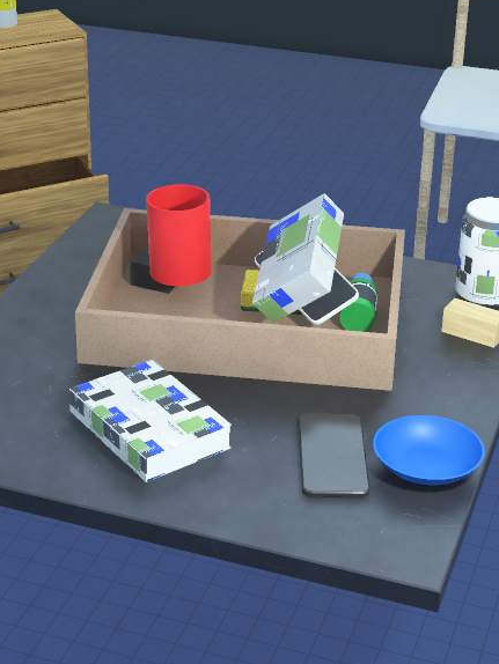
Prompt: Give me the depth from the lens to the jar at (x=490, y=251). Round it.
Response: 6 ft.

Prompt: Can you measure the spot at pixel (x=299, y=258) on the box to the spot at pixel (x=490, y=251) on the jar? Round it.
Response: 1 ft.

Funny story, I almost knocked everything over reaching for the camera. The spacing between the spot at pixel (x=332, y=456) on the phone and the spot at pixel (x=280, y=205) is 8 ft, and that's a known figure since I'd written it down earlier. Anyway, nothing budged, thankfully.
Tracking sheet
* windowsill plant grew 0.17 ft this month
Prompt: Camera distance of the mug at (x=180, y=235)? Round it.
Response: 6 ft.

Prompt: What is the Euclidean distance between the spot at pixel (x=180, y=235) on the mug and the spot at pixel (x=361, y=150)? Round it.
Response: 8 ft.

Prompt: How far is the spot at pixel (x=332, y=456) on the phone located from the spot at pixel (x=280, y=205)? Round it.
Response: 8 ft.

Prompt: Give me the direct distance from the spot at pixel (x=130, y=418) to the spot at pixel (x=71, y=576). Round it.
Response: 4 ft.

